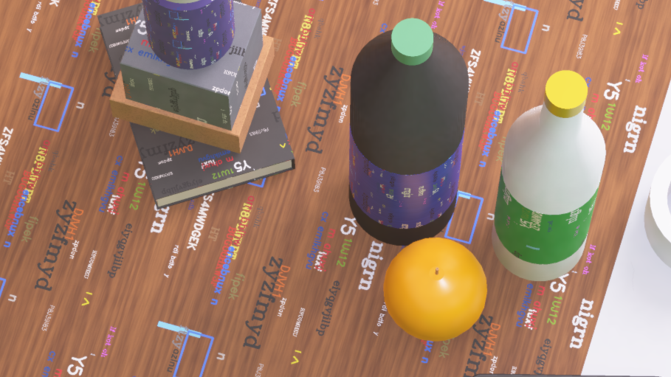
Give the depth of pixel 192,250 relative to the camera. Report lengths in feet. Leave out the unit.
7.6
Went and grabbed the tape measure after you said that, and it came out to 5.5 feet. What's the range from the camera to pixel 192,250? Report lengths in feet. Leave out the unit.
5.5
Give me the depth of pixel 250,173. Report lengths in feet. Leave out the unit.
5.5
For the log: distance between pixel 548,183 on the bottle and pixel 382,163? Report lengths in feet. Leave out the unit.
0.3
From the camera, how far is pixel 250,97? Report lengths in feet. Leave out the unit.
5.5
